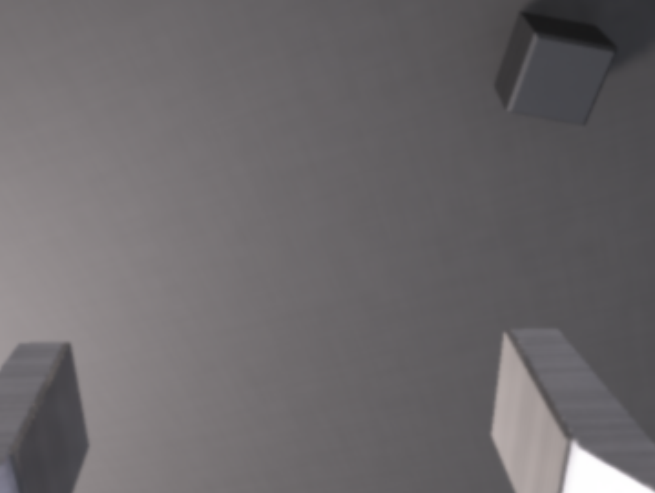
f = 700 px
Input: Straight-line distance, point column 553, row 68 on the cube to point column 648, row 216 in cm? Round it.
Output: About 10 centimeters.
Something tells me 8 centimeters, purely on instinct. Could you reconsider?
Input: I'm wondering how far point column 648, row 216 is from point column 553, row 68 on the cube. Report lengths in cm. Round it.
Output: About 10 centimeters.
